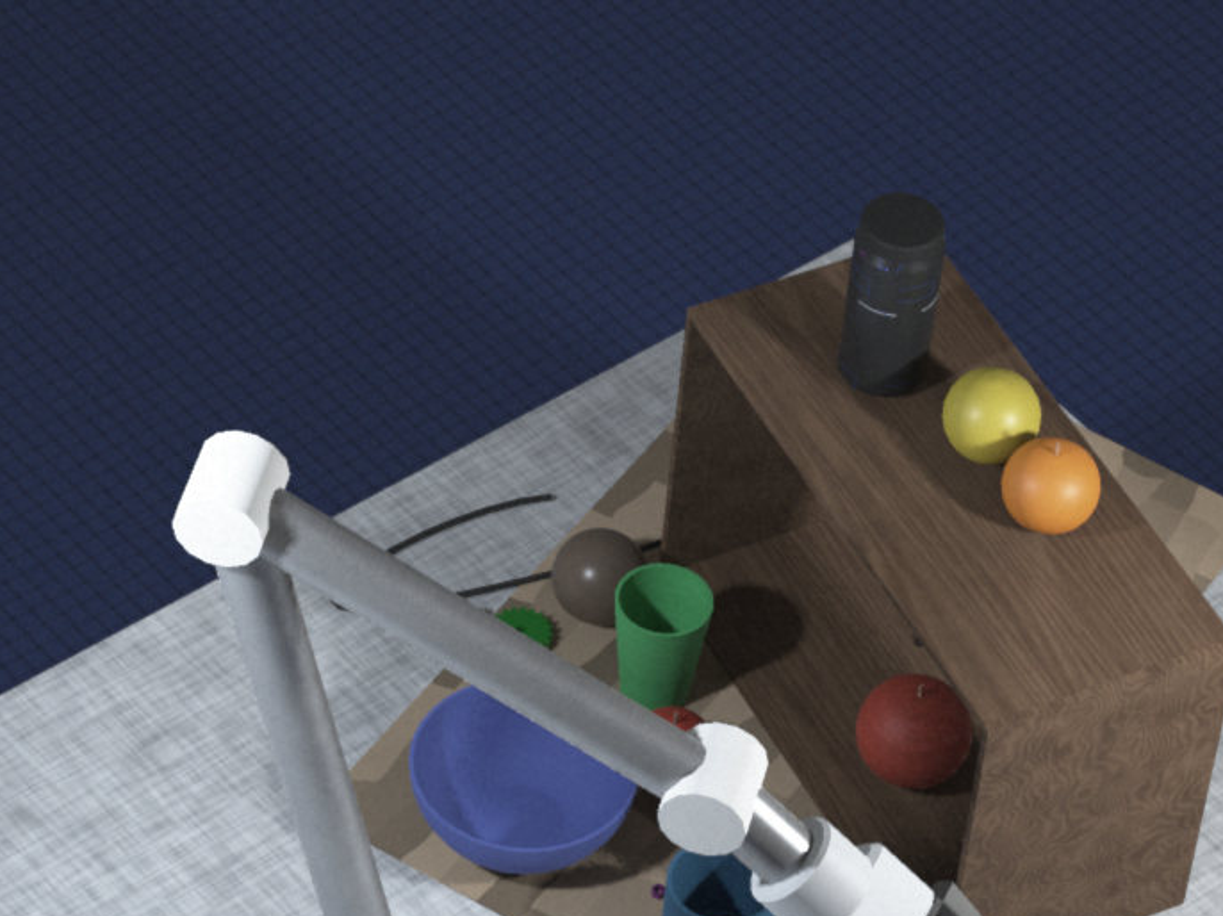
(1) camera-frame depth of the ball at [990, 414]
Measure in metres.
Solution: Roughly 4.1 m from the viewpoint.
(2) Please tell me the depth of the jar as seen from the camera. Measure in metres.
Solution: Roughly 4.1 m from the viewpoint.
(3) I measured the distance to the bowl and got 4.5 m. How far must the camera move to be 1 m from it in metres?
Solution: That would be 3.5 m.
